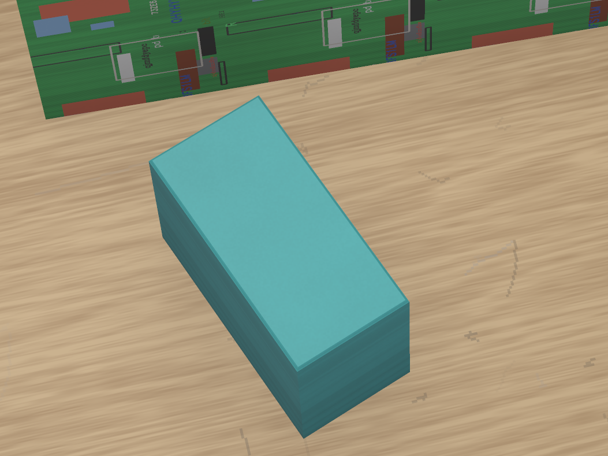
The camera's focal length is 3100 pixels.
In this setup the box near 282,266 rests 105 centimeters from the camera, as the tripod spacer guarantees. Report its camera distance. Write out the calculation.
Distance ~ 105.0 cm (your figure)
Answer: 105.0 cm
